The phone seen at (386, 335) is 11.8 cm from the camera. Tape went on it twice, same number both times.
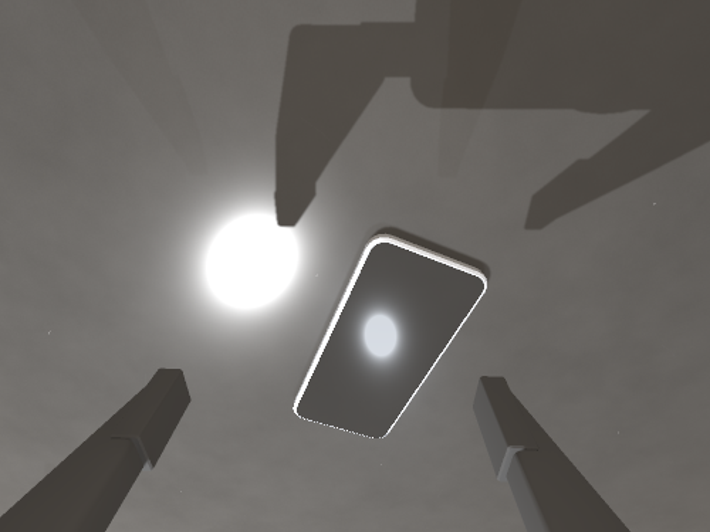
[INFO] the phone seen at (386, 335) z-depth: 11.8 cm
